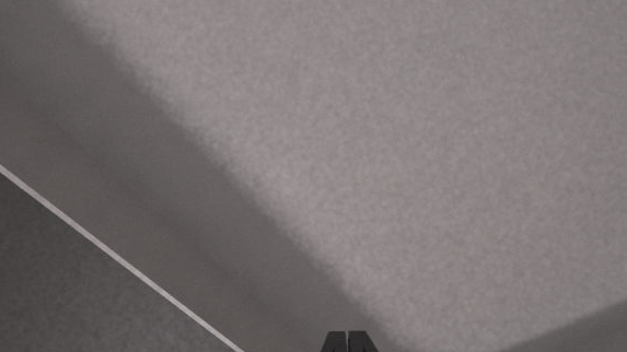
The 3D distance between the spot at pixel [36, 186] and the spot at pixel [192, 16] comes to 6.1 centimetres.
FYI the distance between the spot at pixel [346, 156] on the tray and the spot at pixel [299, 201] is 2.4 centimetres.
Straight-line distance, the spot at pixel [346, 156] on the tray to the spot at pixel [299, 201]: 2.4 centimetres.
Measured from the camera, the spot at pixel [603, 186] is 18.2 centimetres away.
